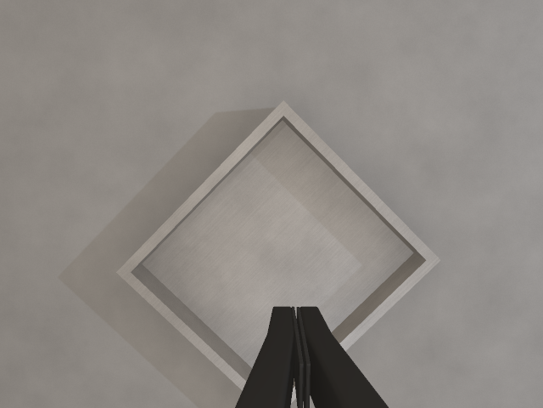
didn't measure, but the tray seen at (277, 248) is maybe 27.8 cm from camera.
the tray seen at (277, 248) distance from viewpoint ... 29 cm
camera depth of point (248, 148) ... 25.9 cm
